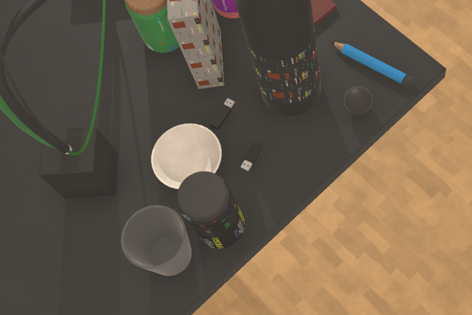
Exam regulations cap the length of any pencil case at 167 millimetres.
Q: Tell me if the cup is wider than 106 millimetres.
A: No
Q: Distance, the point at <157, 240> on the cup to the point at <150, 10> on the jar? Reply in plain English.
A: As the crow flies, the point at <157, 240> on the cup to the point at <150, 10> on the jar is 316 millimetres.
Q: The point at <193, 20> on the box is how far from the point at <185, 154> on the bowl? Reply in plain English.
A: The point at <185, 154> on the bowl and the point at <193, 20> on the box are 207 millimetres apart.
